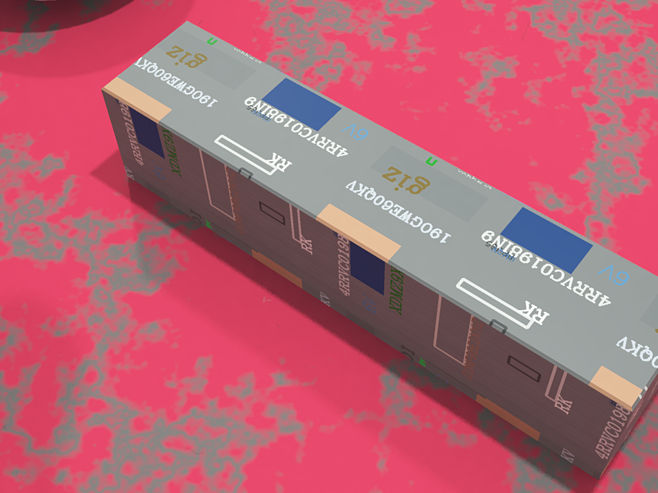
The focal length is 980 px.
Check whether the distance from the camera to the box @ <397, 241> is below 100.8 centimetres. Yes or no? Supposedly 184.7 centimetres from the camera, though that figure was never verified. Yes.
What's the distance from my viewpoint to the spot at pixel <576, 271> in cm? 28.1 centimetres.
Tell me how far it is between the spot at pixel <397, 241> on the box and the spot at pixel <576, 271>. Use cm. 5.2 centimetres.
